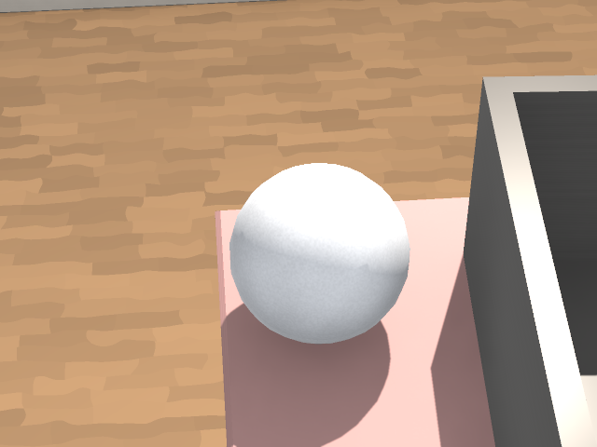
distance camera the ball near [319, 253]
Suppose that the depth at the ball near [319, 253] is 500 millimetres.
500 millimetres
